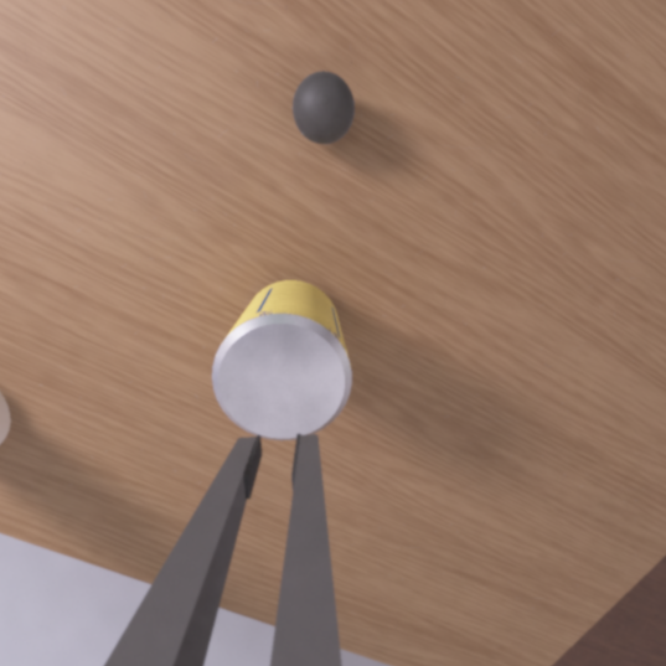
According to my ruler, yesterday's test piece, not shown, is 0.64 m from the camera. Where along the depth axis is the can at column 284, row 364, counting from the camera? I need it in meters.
about 0.187 meters
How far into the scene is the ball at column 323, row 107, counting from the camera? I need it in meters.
about 0.215 meters
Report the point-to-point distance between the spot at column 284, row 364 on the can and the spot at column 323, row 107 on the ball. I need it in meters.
about 0.153 meters
